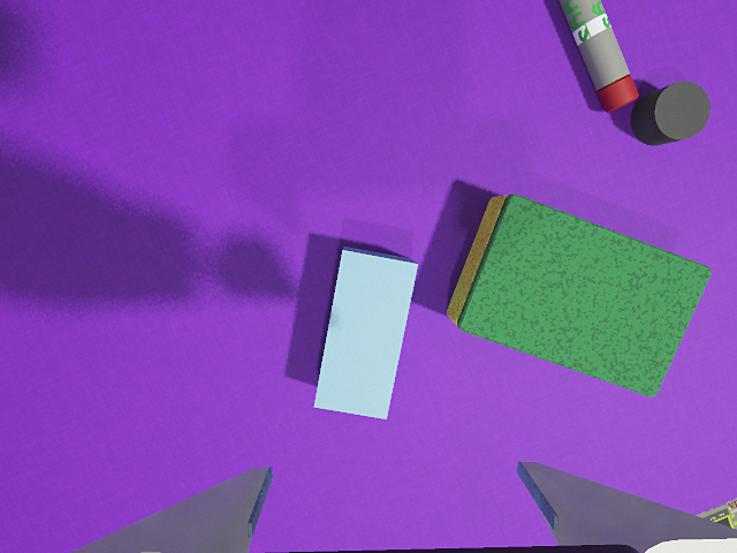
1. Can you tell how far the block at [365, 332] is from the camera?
23.6 cm
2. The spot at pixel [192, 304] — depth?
26 cm
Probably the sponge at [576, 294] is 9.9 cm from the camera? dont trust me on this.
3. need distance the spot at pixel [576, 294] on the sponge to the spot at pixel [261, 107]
19 cm
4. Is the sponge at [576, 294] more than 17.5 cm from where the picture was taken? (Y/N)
Y
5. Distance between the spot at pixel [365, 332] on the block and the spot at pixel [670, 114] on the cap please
19 cm
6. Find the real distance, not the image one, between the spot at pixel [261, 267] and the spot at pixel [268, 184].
4.6 cm
